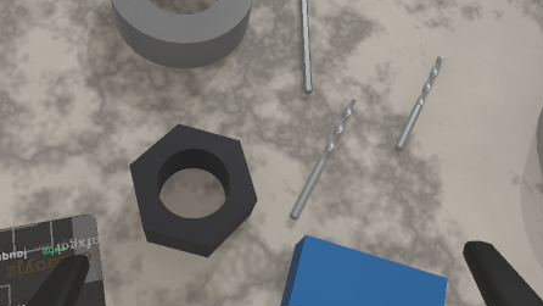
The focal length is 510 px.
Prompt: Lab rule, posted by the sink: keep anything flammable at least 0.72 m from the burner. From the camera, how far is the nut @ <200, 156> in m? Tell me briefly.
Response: The camera depth at the nut @ <200, 156> is 0.183 m.

